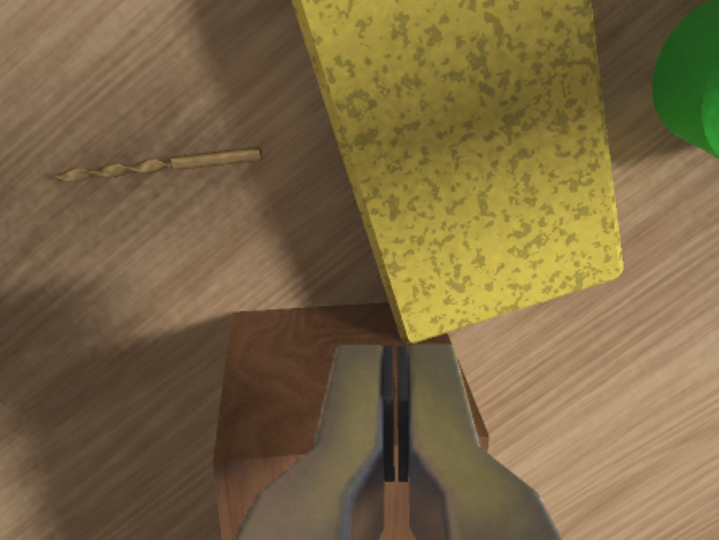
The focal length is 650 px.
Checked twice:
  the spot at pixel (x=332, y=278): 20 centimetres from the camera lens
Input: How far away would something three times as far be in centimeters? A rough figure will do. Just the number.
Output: 60
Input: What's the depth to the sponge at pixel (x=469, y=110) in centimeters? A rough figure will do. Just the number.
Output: 15
